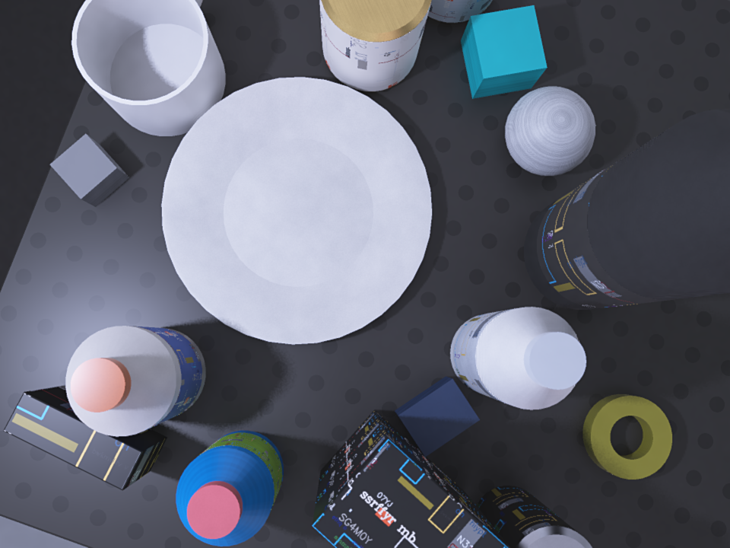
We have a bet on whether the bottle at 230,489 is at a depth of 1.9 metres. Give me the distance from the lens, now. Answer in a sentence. The distance between the lens and the bottle at 230,489 is 0.449 metres.
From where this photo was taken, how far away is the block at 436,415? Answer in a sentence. The depth of the block at 436,415 is 0.551 metres.
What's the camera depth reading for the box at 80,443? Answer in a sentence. The range from the camera to the box at 80,443 is 0.506 metres.
